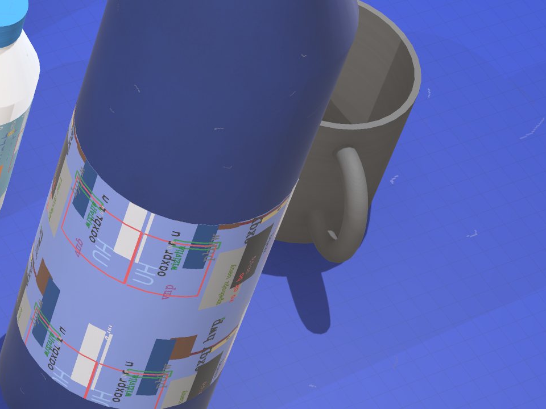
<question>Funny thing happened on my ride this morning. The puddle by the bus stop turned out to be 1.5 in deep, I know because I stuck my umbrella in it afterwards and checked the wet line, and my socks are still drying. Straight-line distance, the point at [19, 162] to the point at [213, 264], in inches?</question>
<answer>8.3</answer>
